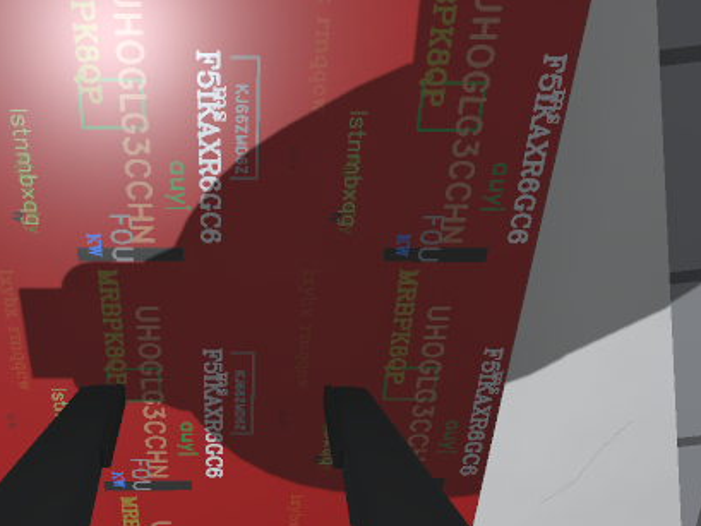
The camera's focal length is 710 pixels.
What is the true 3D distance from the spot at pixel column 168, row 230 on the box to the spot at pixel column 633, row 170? Around 0.115 meters, point to point.
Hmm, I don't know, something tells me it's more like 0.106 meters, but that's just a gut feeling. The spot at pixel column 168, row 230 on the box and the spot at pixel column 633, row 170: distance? roughly 0.115 meters
